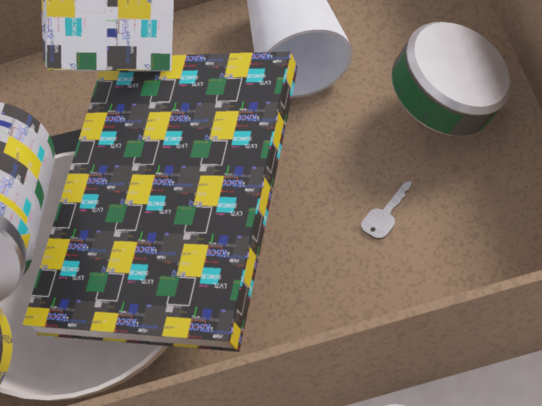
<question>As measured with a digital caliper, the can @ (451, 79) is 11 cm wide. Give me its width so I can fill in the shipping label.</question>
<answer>The span of the can @ (451, 79) from edge to edge is 11 cm.</answer>
